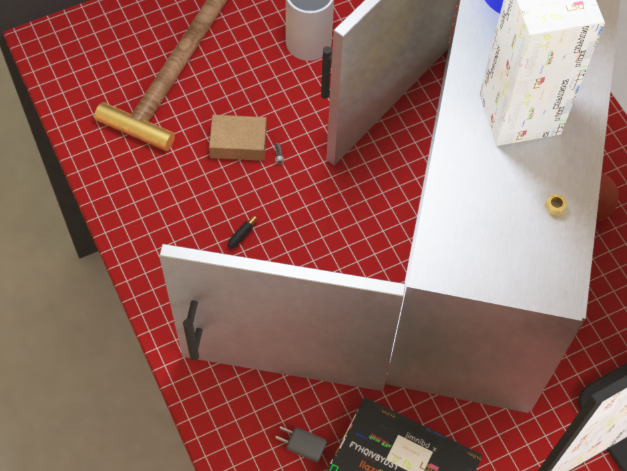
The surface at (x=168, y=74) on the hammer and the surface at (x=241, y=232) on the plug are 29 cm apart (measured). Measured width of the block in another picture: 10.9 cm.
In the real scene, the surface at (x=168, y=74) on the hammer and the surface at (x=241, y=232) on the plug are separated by 29 cm, point to point.
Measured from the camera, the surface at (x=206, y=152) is 176.5 cm away.
